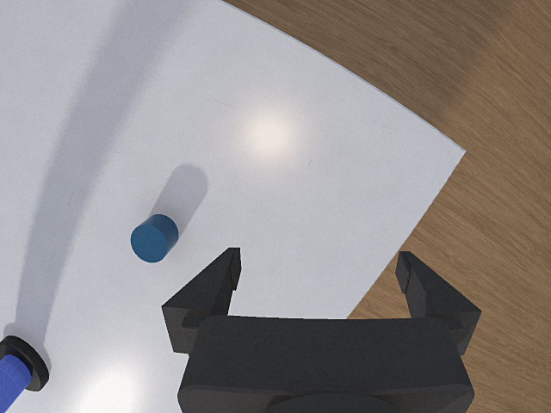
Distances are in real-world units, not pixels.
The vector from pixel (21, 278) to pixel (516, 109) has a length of 1.372 m.
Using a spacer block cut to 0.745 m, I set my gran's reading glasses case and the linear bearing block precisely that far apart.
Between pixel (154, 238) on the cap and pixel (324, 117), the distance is 0.174 m.
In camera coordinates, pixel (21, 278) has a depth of 0.372 m.
